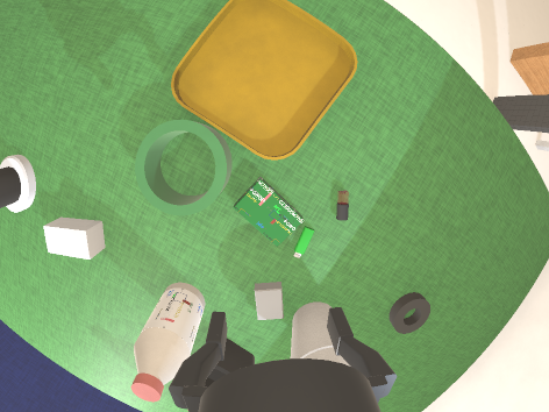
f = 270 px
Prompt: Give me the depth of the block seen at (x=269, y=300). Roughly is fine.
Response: The block seen at (x=269, y=300) sits about 0.33m away.

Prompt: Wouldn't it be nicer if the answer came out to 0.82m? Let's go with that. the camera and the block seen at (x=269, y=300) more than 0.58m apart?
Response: no

